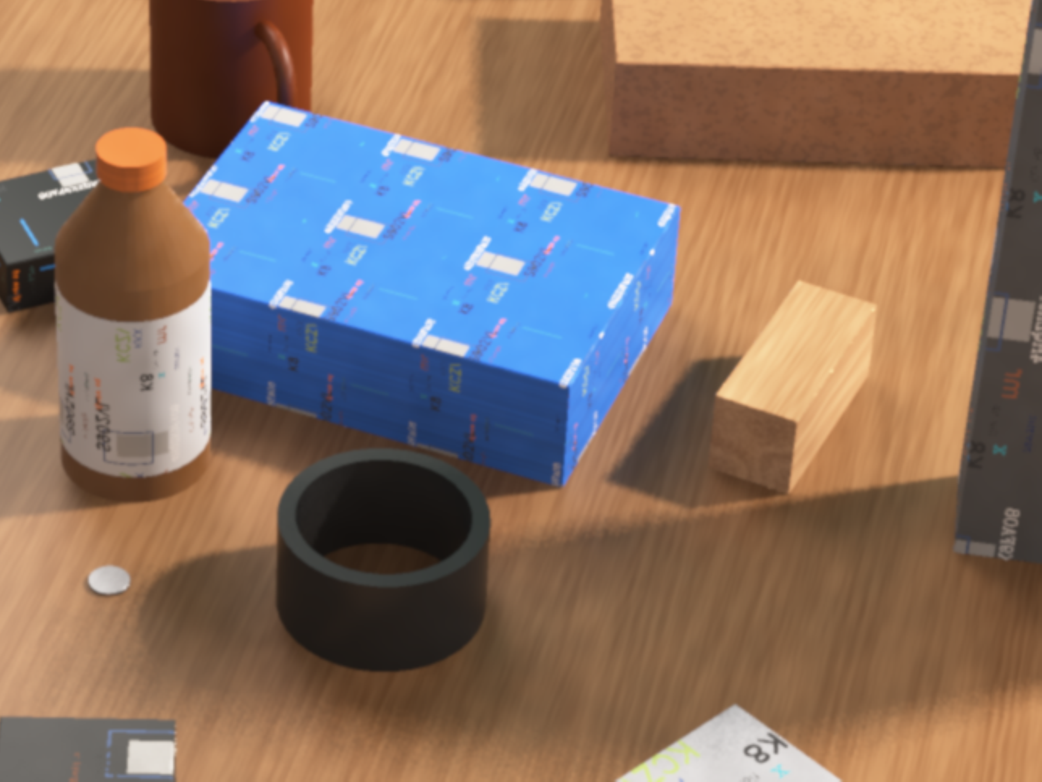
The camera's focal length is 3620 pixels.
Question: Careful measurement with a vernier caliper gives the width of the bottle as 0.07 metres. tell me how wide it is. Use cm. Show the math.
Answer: Physical size = 7.0 cm (from the question)
Answer: 7.0 cm
